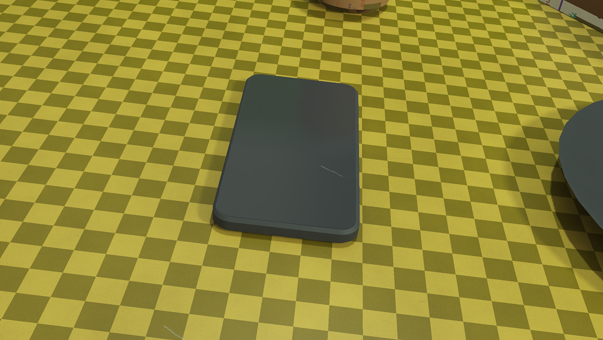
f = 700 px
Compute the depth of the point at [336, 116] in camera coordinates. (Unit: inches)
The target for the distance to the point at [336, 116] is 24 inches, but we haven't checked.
16.1
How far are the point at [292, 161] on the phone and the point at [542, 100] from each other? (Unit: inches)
7.8
